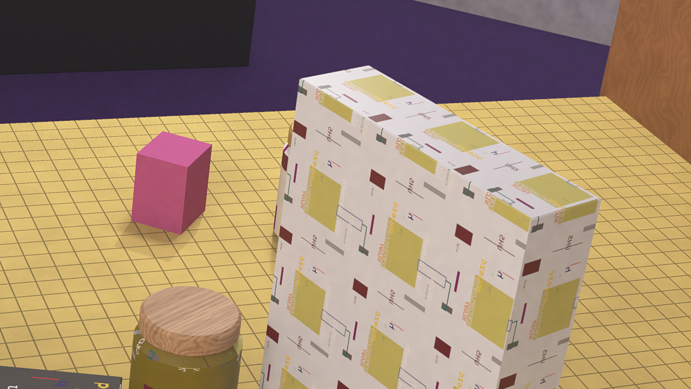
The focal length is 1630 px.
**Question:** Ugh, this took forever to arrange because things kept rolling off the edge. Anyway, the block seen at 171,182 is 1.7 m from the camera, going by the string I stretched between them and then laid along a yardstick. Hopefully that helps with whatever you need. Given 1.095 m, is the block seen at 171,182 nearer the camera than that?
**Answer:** no

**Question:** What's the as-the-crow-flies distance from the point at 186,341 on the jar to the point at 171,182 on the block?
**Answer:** 0.48 m

